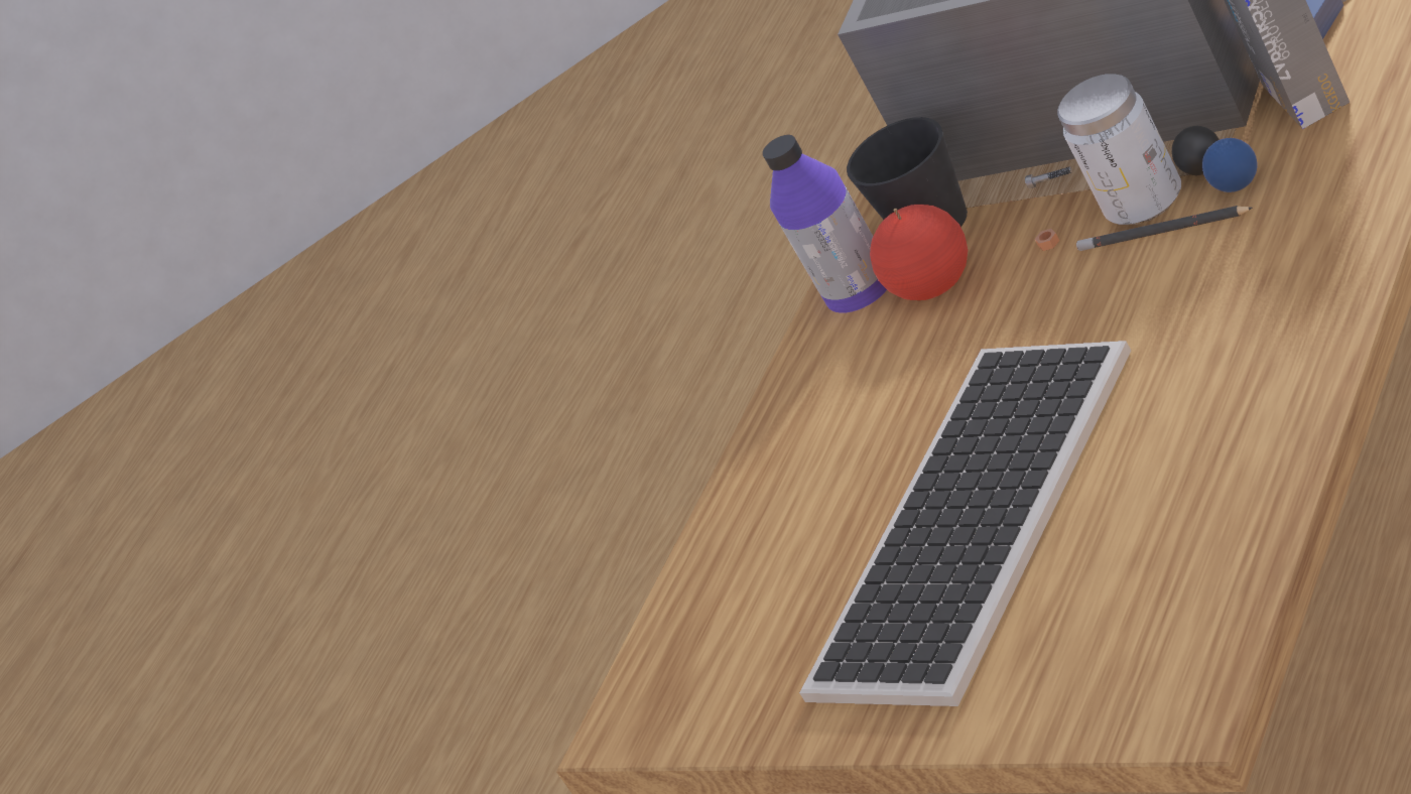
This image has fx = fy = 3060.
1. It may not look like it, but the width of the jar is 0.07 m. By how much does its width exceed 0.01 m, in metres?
0.06 m
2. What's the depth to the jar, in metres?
2.54 m
